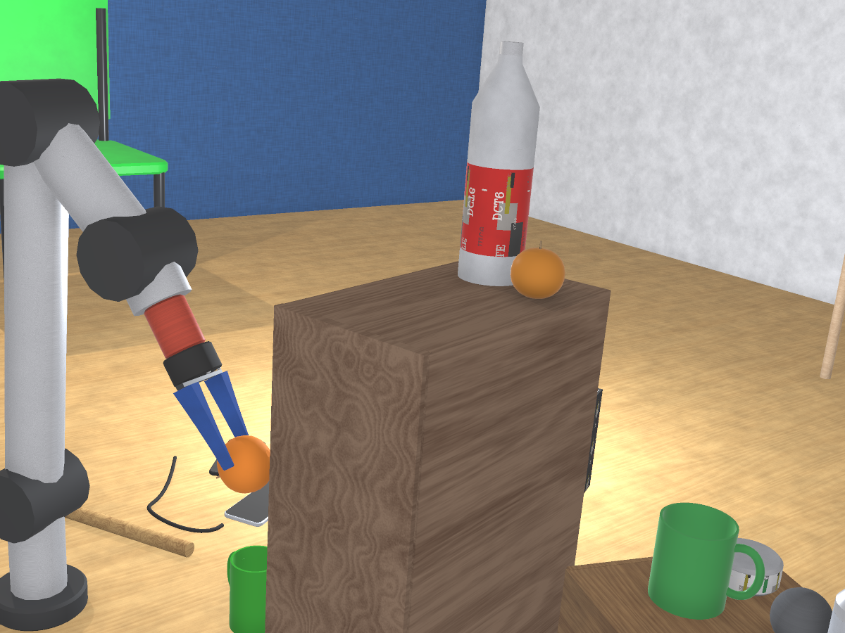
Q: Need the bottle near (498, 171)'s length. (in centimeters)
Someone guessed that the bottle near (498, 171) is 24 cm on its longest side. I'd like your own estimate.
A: 31.2 cm.
